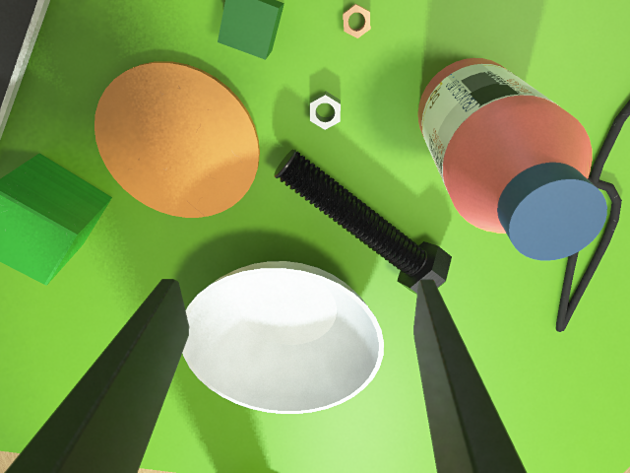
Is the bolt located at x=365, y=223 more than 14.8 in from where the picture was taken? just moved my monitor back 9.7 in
no
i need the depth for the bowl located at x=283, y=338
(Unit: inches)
The bowl located at x=283, y=338 sits 13.1 in from the camera.
